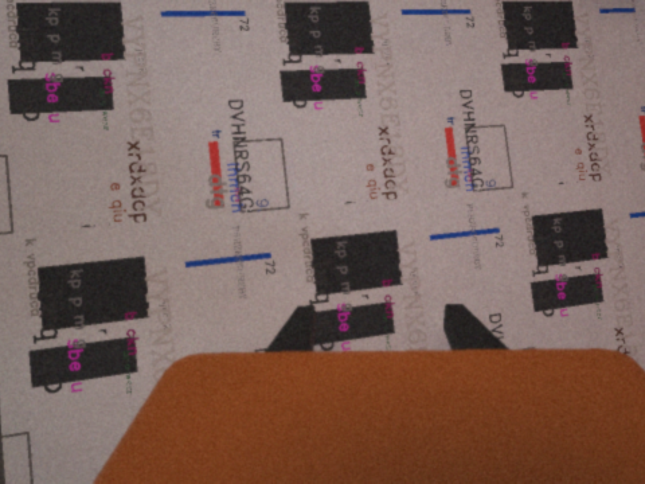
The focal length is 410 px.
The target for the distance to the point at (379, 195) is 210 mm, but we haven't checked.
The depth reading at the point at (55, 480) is 158 mm.
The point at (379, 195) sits 178 mm from the camera.
